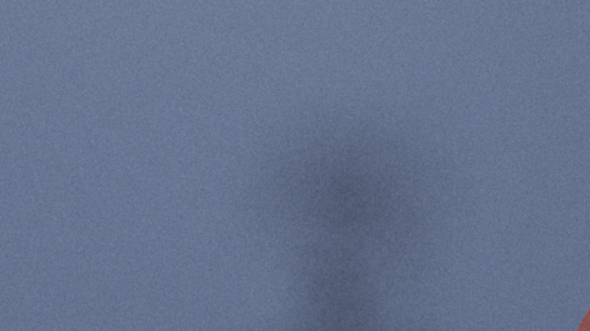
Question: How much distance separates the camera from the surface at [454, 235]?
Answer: 254 millimeters.

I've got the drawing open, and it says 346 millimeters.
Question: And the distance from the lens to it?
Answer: That's 346 millimeters.

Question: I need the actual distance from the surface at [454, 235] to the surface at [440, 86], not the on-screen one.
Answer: It comes to 96 millimeters.

